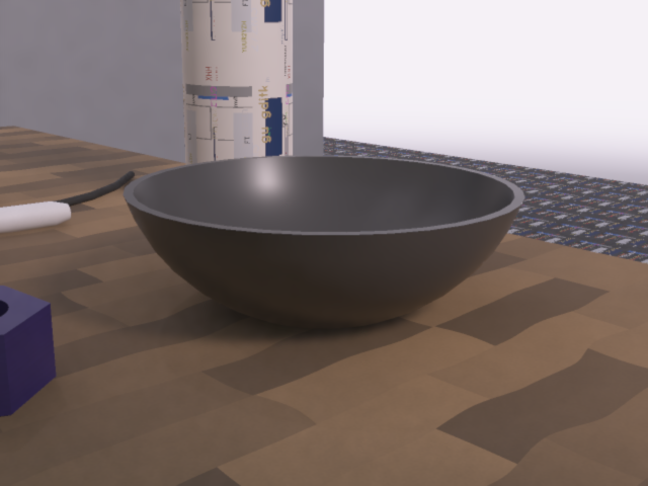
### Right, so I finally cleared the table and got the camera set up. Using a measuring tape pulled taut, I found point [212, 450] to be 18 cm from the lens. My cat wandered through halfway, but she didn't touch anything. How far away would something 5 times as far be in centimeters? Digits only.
90

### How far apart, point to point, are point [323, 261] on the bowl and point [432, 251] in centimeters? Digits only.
3

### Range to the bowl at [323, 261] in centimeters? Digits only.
21.2

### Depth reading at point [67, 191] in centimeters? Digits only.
44.5

